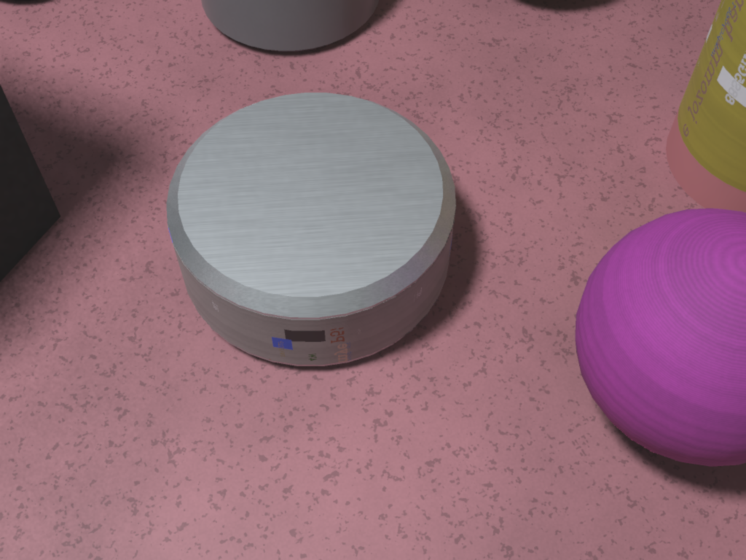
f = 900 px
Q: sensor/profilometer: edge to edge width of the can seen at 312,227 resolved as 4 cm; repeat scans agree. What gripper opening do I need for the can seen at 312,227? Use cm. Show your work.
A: True size = 4.0 cm (your figure)
So the width is 4.0 cm.
